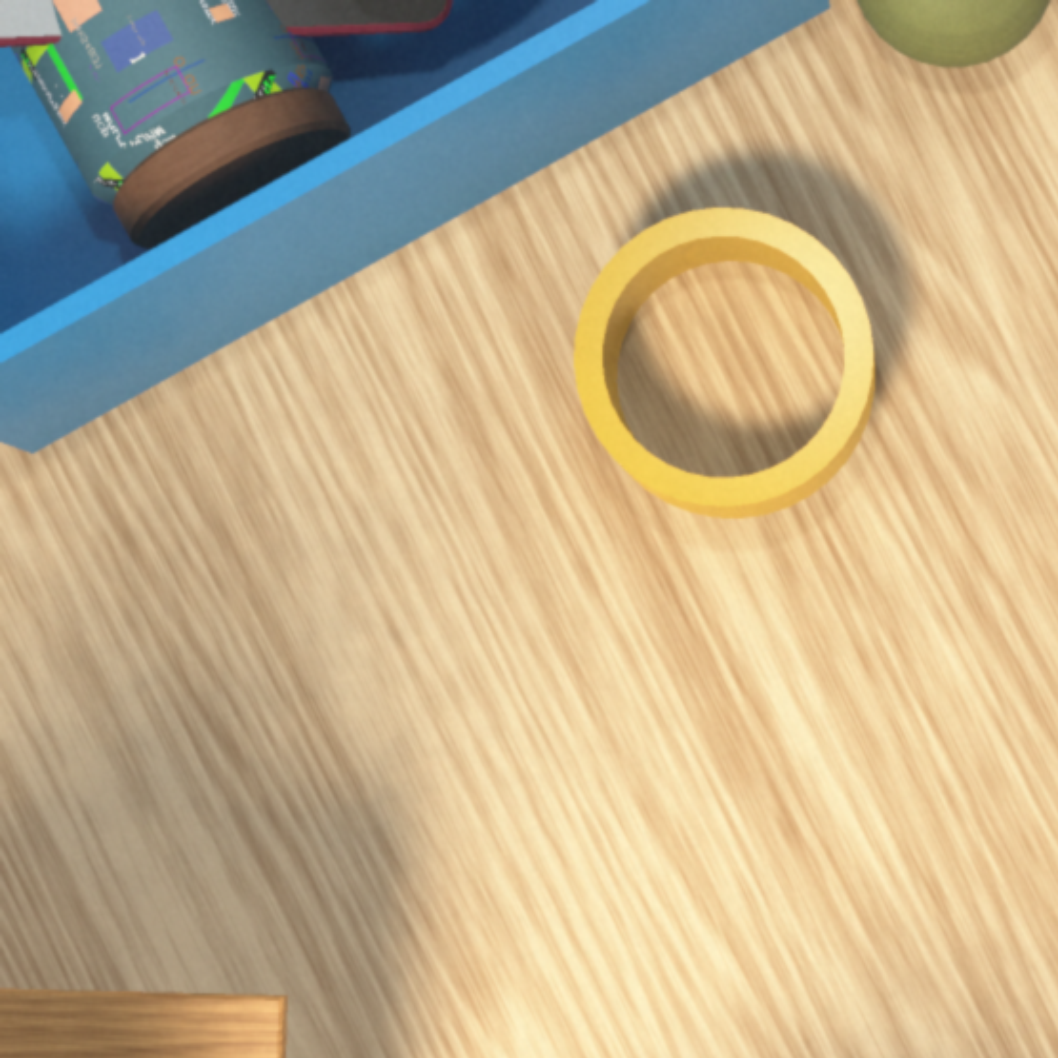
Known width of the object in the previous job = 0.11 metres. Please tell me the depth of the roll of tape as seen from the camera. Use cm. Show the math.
Real size ≈ 9.7 cm
Edges: (619, 252), (837, 470)
Size in the image = √((837 − 619)² + (470 − 252)²) = 308 px
Focal length ≈ 3080 px
Depth = focal length × real size ÷ size in the image = 3080 × 9.7 ÷ 308 = 97.0 cm
